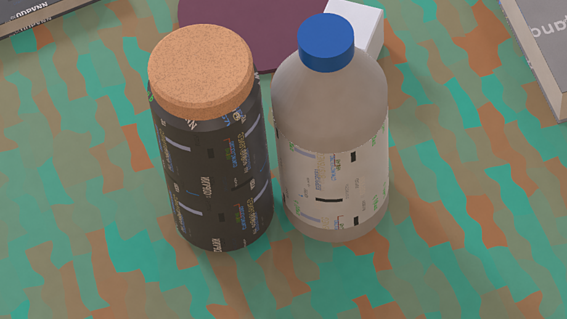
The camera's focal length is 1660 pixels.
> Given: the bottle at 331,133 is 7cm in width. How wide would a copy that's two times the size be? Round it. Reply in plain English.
That comes to 14cm.
